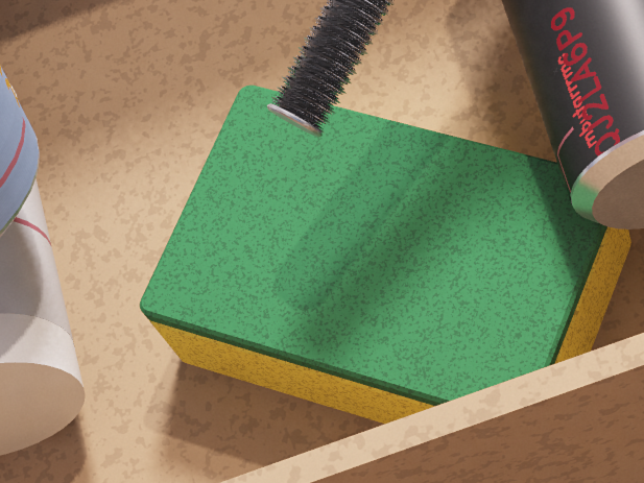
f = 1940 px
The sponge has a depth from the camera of 512 mm.
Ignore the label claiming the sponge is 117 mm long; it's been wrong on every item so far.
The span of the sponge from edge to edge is 79 mm.
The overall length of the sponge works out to 118 mm.
